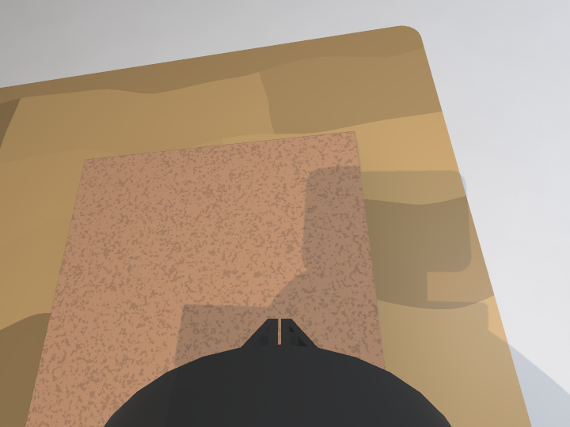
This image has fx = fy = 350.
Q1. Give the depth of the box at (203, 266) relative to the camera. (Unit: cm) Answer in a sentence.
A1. In camera coordinates, the box at (203, 266) has a depth of 17.3cm.

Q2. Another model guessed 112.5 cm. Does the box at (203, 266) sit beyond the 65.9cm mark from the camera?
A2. no

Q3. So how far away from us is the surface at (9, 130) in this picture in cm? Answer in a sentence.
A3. Relative to the camera, the surface at (9, 130) sits at a depth of 26.9cm.

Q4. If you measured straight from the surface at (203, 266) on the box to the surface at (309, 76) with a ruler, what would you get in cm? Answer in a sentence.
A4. The vector from the surface at (203, 266) on the box to the surface at (309, 76) has a length of 15.5cm.

